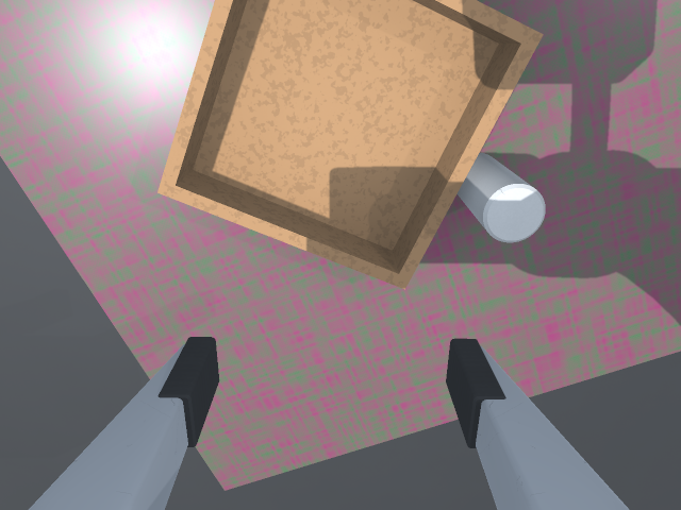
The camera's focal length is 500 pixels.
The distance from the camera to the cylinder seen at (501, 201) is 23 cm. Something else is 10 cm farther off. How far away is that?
That comes to 33 cm.
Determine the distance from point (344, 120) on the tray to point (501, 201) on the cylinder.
Straight line: 10.3 cm.
